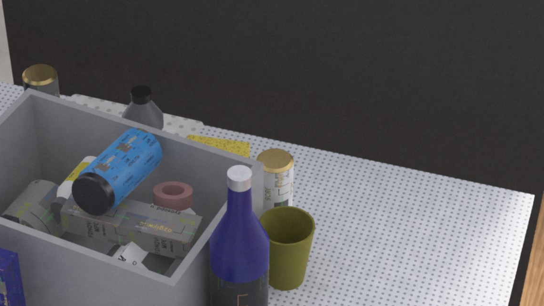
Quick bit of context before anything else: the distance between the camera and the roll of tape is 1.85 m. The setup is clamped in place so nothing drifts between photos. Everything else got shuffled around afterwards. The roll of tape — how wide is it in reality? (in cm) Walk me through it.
Depth = 185.0 cm (as stated)
Edge pixels: (153, 194), (192, 196)
Span in pixels = sqrt((192 - 153)^2 + (196 - 194)^2) = 39 px
Focal length: about 1310 px
Actual span = depth * span in pixels / focal length = 185.0 * 39 / 1310 = 5.5 cm
